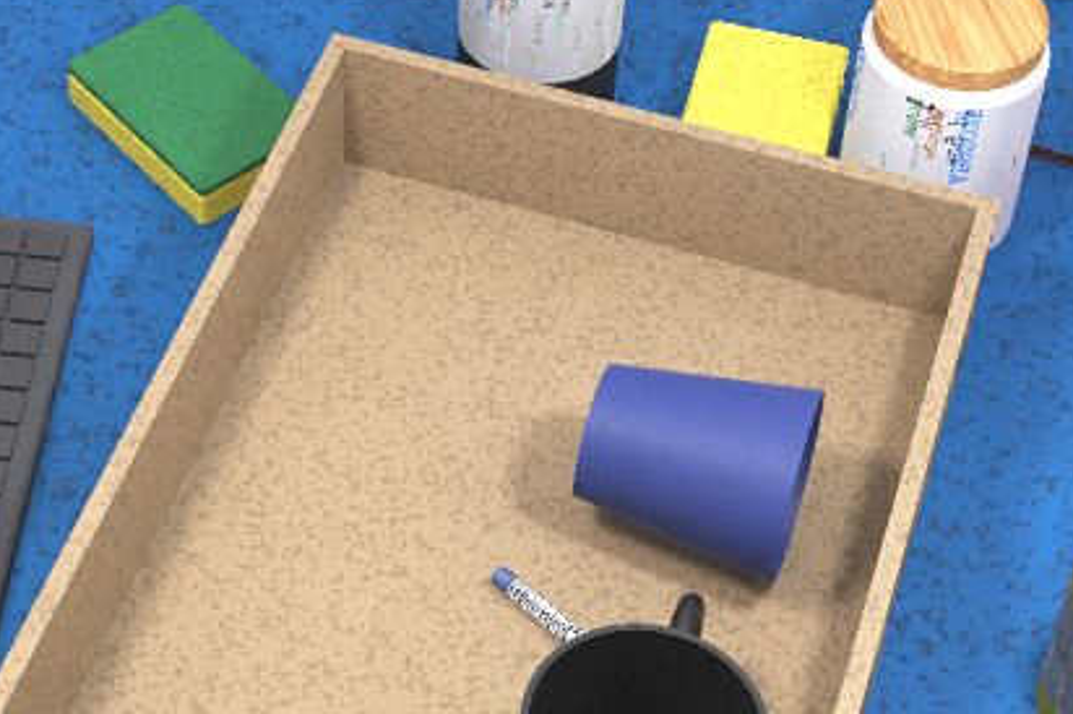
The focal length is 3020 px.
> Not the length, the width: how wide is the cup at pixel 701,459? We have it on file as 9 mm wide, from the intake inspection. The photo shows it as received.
That 9 mm doesn't fit this picture. I'd estimate 9 centimeters.
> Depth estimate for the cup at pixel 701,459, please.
Approximately 118.4 centimeters
